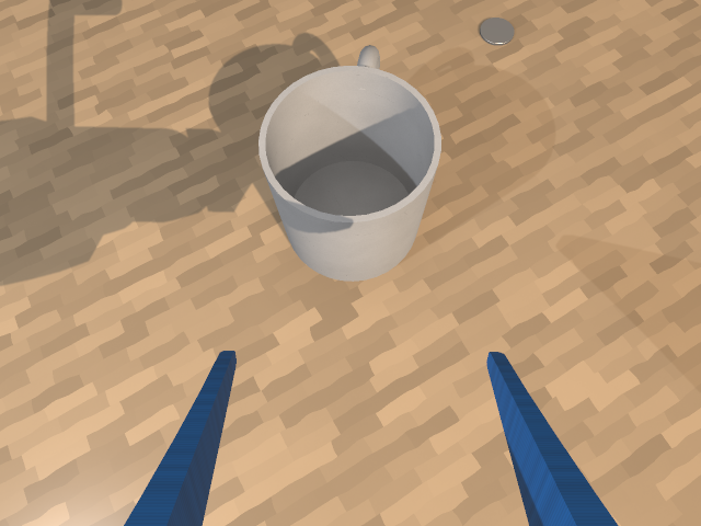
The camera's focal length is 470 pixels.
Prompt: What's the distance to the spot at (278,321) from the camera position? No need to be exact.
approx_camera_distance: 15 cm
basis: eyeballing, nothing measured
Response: 26 cm

